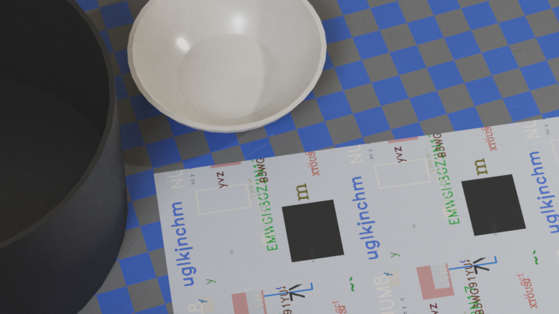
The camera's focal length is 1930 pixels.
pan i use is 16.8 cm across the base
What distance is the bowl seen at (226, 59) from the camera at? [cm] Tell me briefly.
Measured from the camera, the bowl seen at (226, 59) is 115.8 cm away.
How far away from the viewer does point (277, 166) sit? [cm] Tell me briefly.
Point (277, 166) is at a depth of 112.2 cm.
